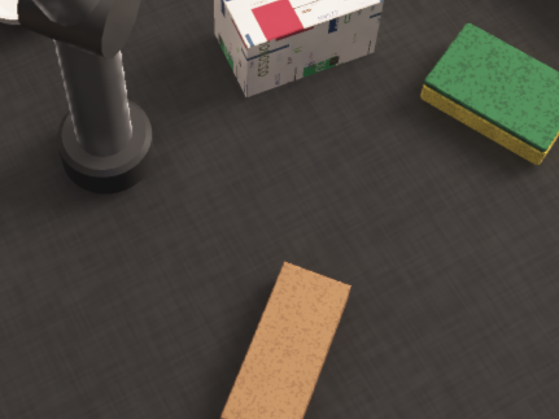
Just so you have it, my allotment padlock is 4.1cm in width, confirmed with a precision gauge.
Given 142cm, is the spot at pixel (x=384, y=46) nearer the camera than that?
Yes.
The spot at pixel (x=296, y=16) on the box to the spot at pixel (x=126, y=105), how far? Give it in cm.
I get 15cm.
